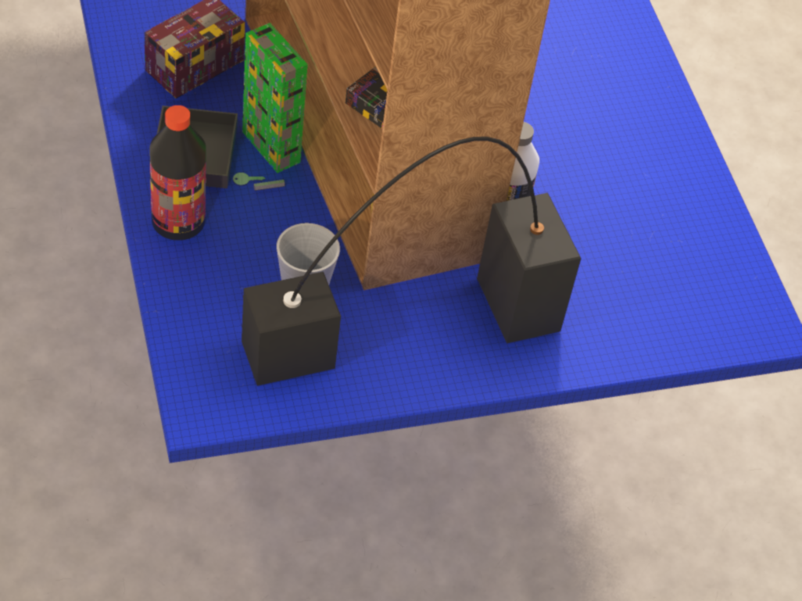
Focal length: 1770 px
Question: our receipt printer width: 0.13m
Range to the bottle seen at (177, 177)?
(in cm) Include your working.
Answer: Real span ~ 6.8 cm
Edge pixels: (150, 173), (205, 173)
Span in pixels = 205 - 150 = 55 px
Distance = focal length * real span / span in pixels = 1770 * 6.8 / 55 = 218.8 cm
